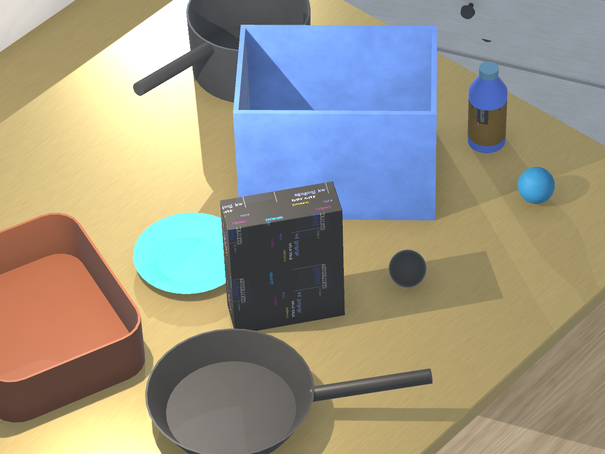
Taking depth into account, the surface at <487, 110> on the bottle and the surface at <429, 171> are 0.17 metres apart.
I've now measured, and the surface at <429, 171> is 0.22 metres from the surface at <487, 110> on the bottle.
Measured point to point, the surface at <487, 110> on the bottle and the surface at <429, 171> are 0.22 metres apart.
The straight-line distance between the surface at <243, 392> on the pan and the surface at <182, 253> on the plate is 0.37 metres.
